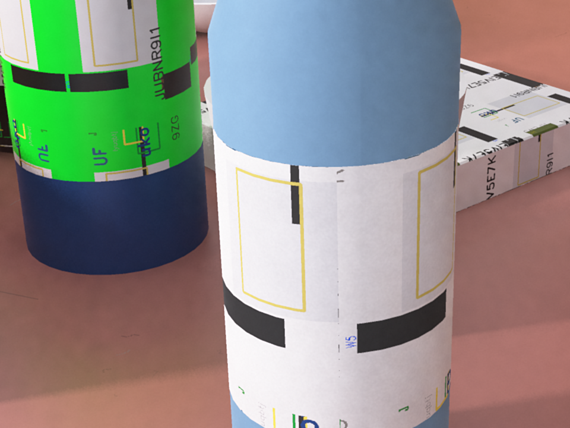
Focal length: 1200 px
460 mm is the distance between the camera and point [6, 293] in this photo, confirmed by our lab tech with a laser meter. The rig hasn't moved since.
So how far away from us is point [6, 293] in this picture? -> 460 mm
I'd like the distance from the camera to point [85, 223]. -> about 461 mm
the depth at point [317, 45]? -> about 258 mm
